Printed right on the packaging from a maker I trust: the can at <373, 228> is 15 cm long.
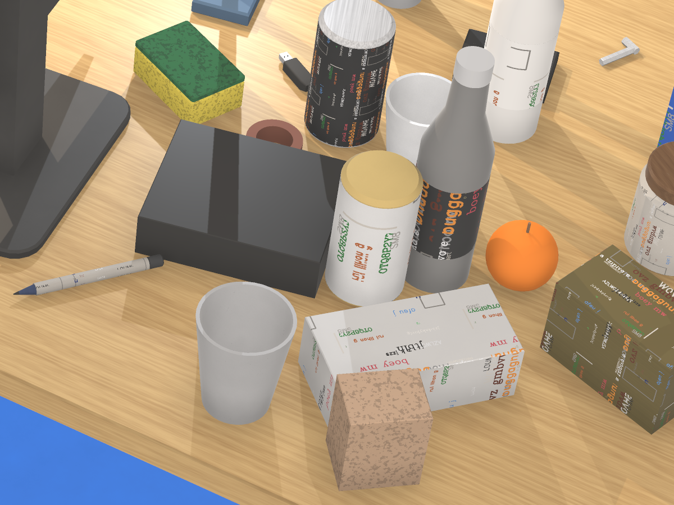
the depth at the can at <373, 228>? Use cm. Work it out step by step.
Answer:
Actual span ~ 15.0 cm (from the question)
Endpoints: (360, 306), (386, 151)
Apparent span = sqrt((386 - 360)**2 + (306 - 151)**2) = 157 px
Focal length ~ 2590 px
Depth = focal length * actual span / apparent span = 2590 * 15.0 / 157 = 247.5 cm
